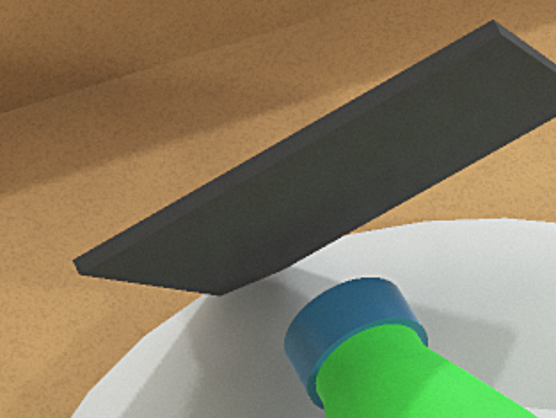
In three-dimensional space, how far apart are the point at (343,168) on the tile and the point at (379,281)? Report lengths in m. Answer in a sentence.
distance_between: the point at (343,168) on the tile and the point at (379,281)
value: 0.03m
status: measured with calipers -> It comes to 0.03m.
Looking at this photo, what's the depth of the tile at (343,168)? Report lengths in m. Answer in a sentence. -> It's 0.42m away.
